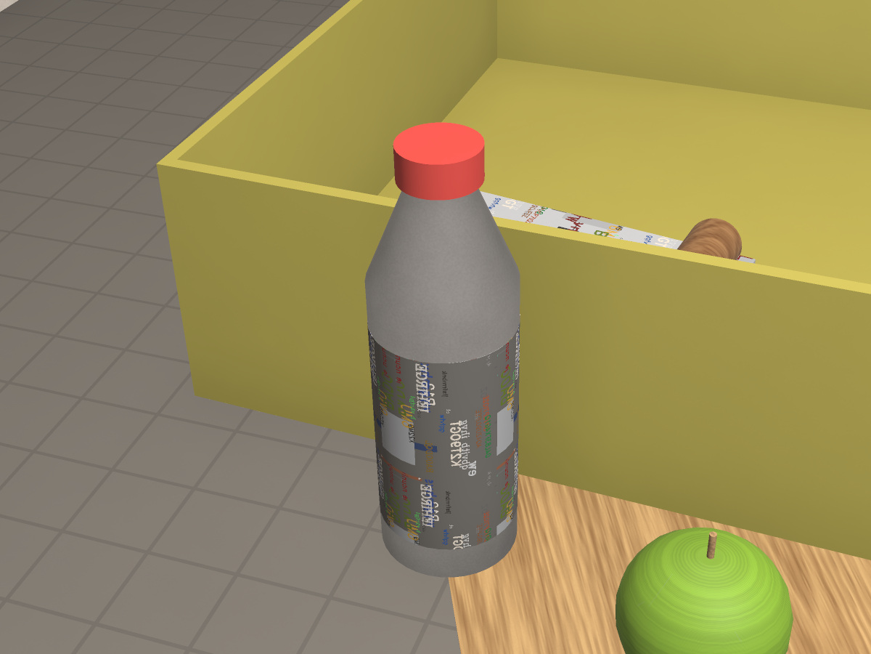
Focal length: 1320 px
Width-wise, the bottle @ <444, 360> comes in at 0.05 m.
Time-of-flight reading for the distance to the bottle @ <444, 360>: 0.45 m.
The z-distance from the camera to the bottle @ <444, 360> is 0.45 m.
